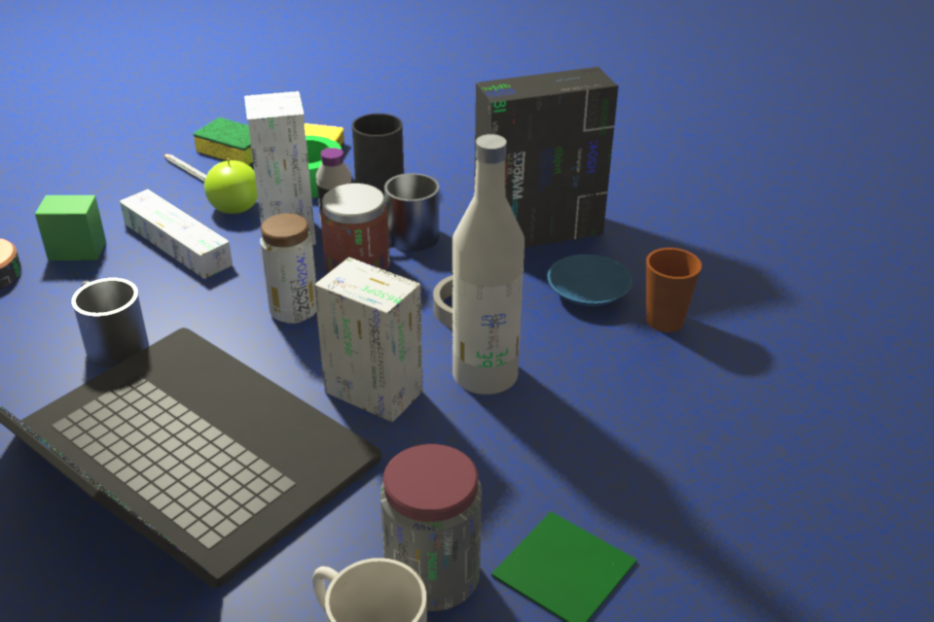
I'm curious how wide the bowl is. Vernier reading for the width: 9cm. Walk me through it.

Actual size = 9.0 cm (given)
Answer: 9.0 cm
